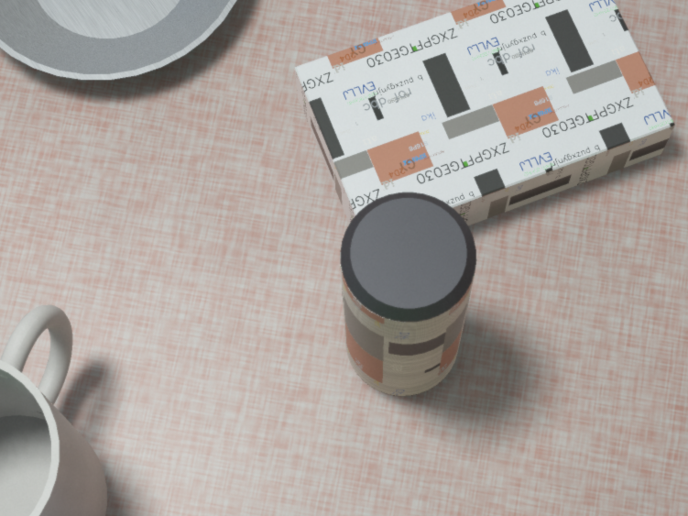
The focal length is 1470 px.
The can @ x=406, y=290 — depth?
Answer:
0.563 m
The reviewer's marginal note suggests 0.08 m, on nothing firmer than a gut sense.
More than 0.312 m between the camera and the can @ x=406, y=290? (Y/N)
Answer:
Y
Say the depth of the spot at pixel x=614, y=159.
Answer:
0.702 m
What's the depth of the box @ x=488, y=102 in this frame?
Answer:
0.693 m
